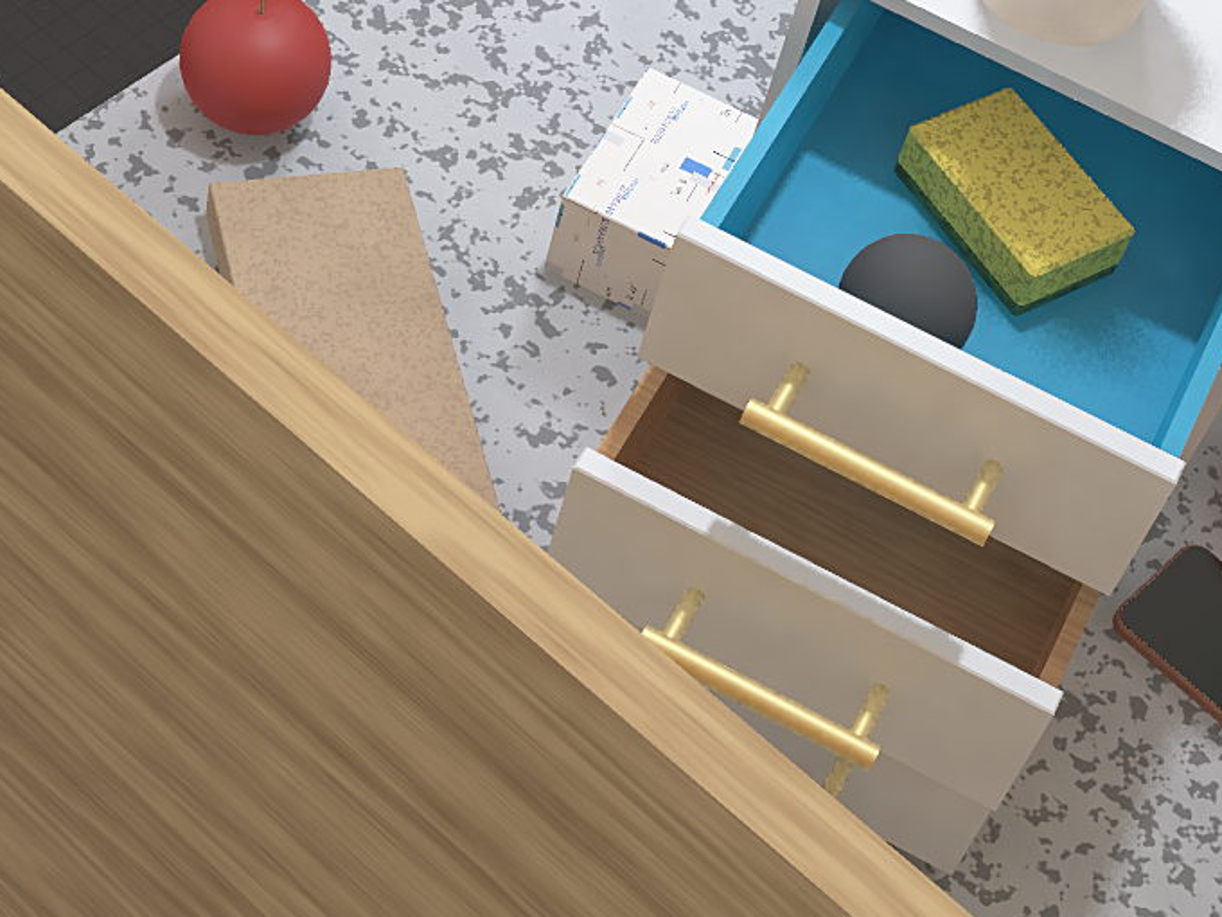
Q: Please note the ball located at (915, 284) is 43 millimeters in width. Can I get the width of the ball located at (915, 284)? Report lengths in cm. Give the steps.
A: Actual size: about 4.3 cm (your figure)
No estimate is needed, so the answer is 4.3 cm.
